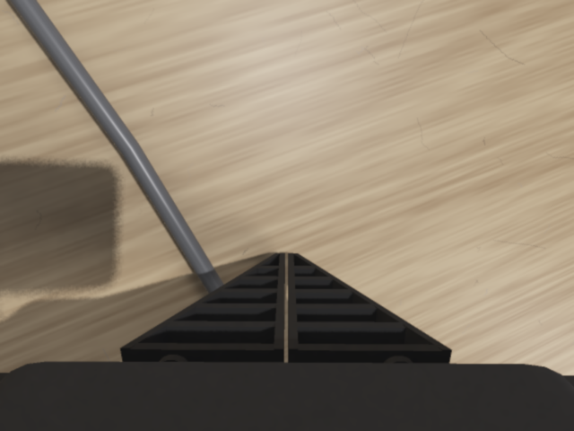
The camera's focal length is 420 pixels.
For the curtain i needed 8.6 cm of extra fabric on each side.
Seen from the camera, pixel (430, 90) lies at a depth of 13.3 cm.
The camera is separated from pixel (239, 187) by 12.3 cm.
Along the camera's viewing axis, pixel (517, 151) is 14.5 cm out.
